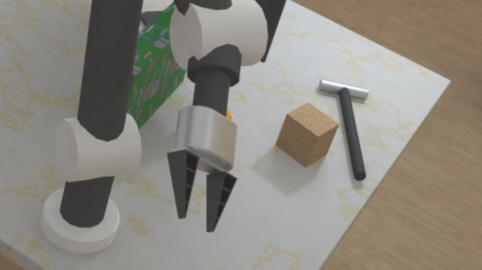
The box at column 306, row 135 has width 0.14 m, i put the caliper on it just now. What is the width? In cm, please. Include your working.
Actual size = 14.0 cm, as given
So the width is 14.0 cm.
